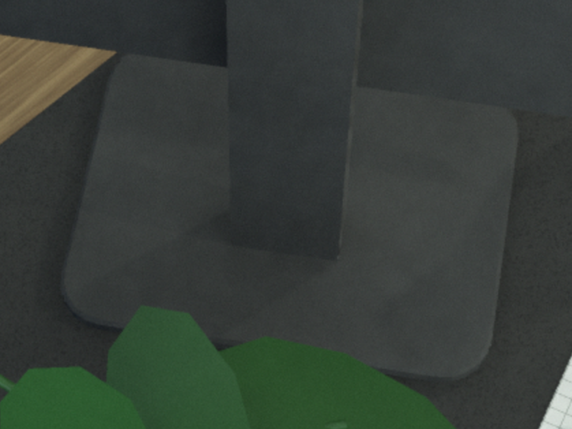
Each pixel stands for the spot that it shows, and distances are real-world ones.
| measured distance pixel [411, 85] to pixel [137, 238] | 18.5 cm. |
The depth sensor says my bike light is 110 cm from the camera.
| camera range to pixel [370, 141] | 105 cm. |
